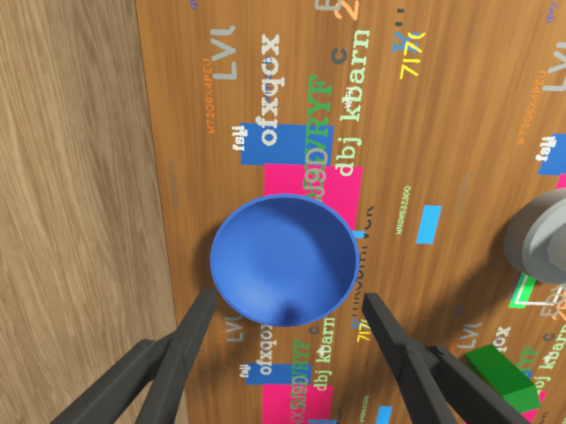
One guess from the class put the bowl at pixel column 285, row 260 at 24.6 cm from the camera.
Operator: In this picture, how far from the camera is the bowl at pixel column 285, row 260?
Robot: 21.1 cm
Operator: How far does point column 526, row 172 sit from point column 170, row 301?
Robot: 131.5 cm
